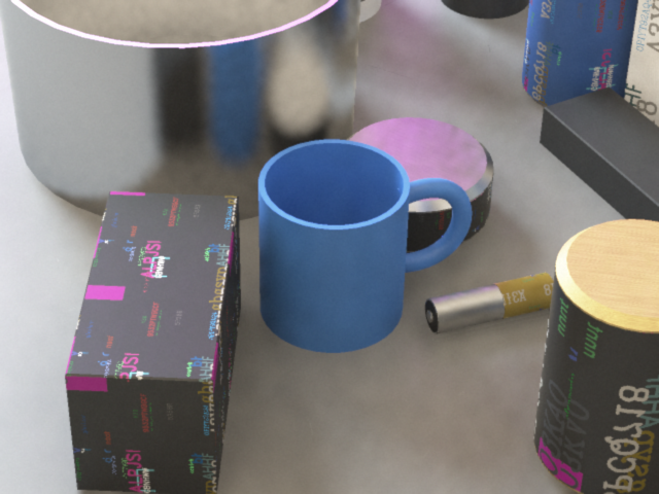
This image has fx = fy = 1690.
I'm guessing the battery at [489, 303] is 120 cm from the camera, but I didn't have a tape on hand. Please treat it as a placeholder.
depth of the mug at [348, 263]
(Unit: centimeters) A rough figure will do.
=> 80 cm
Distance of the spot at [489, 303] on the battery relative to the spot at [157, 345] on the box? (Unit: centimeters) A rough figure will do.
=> 19 cm
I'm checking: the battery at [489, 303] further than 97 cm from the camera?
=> nope
